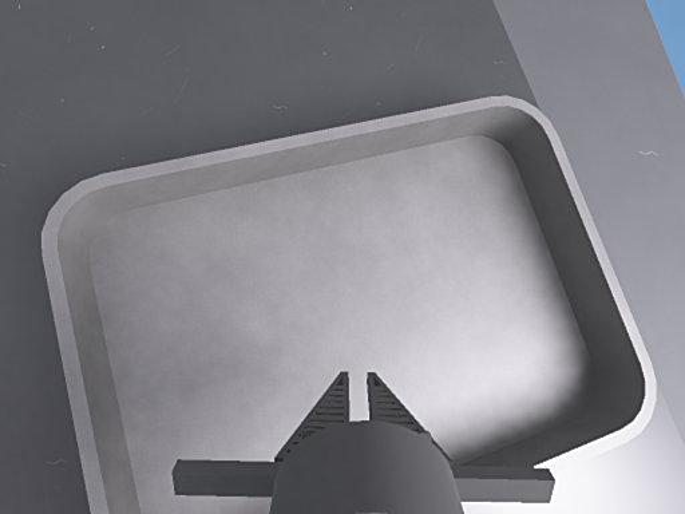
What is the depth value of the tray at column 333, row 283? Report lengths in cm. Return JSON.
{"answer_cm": 25.8}
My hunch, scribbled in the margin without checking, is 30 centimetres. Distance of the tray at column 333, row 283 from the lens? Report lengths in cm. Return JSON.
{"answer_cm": 25.8}
